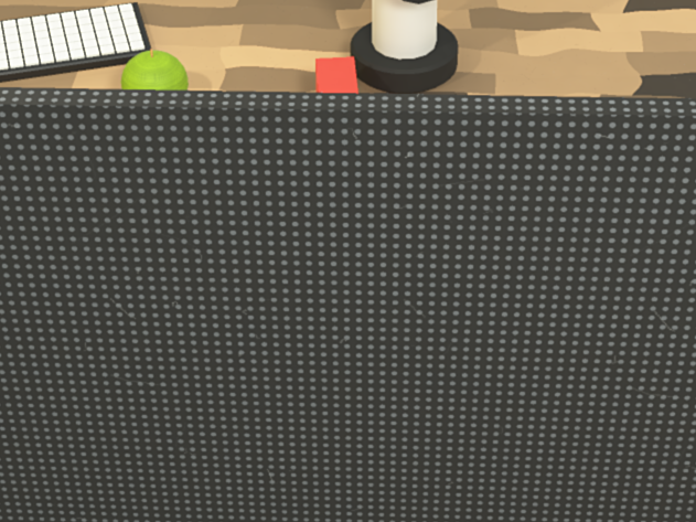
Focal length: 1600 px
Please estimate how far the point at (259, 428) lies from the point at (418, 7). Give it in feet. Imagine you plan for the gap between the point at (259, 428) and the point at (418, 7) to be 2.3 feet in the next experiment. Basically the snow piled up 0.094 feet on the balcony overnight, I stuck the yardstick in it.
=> about 2.7 feet
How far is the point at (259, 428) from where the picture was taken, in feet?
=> about 4 feet
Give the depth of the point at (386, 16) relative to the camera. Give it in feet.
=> about 6.3 feet
